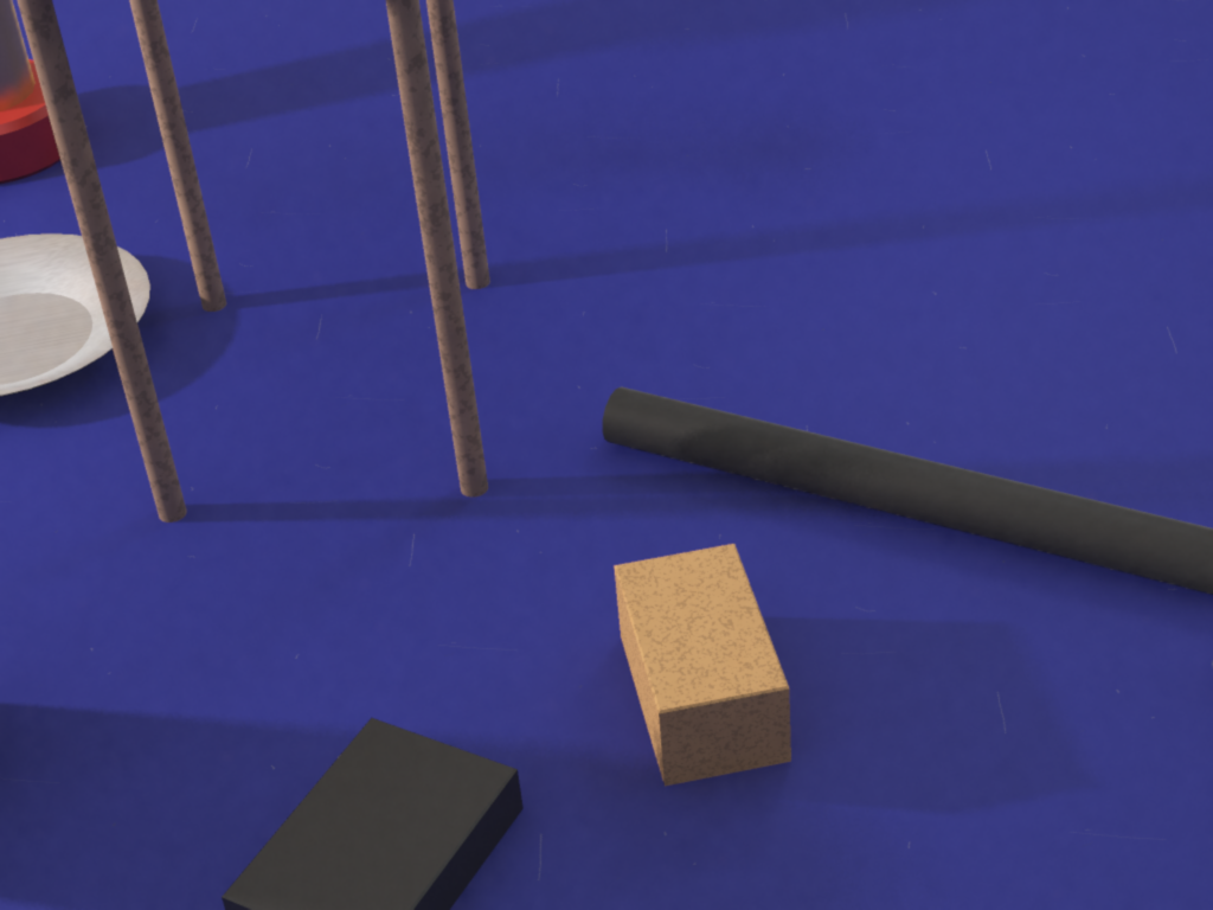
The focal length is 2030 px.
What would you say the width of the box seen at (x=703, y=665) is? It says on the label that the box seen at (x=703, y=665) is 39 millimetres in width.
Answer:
39 millimetres
